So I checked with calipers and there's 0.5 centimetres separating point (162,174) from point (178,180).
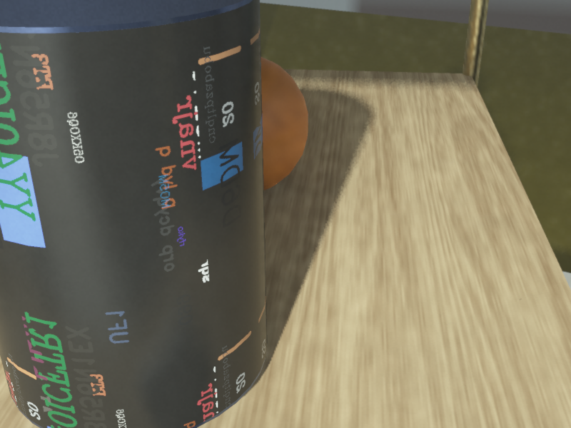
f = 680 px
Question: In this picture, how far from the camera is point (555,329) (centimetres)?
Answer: 26.7 centimetres

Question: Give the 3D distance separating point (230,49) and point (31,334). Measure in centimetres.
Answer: 9.9 centimetres

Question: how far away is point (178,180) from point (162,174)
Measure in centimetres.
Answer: 0.5 centimetres

